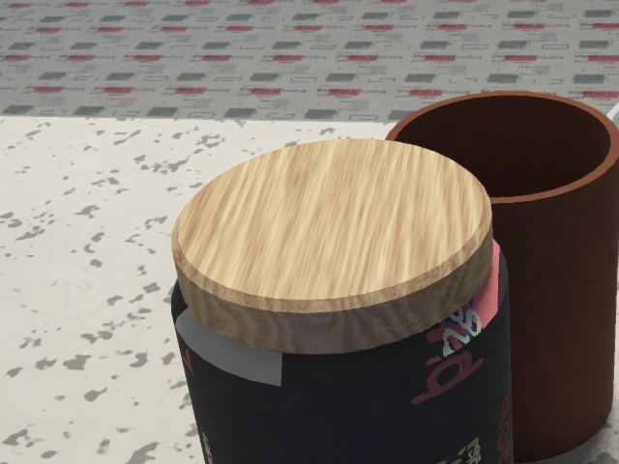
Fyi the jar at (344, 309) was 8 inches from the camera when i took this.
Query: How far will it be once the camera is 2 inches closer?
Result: 6 inches
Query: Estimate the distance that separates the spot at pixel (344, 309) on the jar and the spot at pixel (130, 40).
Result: about 87 inches
